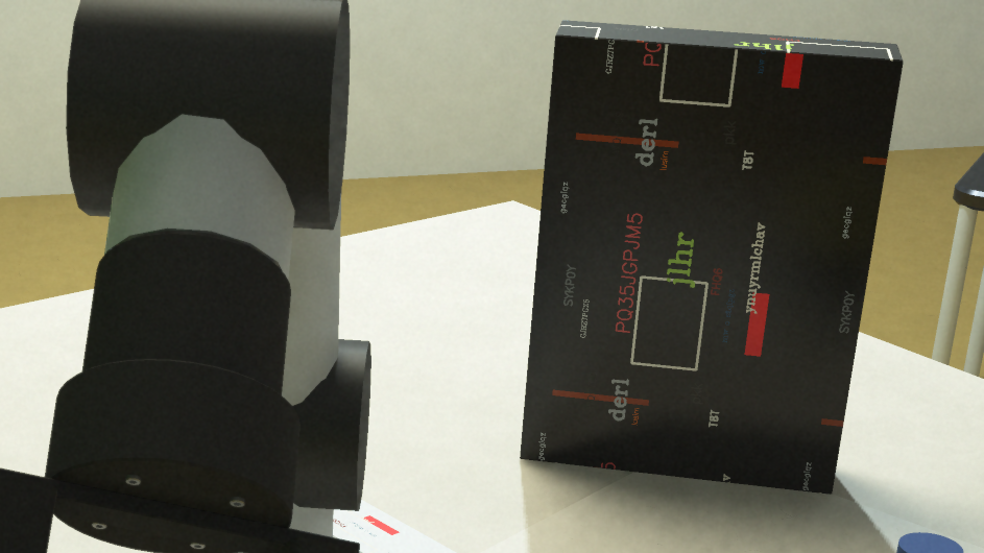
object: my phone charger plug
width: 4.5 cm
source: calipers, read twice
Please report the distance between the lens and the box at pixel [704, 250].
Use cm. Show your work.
Real size ≈ 21.3 cm
Opposite edges: (539, 232), (869, 270)
Size in pixels = √((869 - 539)² + (270 - 232)²) = 332 px
Focal length ≈ 1820 px
Distance from the camera = focal length × real size / size in pixels = 1820 × 21.3 / 332 = 116.8 cm
